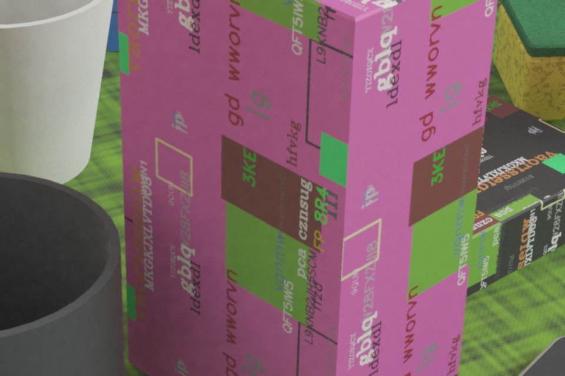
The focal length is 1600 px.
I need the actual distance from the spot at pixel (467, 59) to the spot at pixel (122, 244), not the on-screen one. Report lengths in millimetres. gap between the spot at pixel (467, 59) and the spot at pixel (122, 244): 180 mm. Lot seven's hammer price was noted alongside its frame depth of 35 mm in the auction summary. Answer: 180 mm
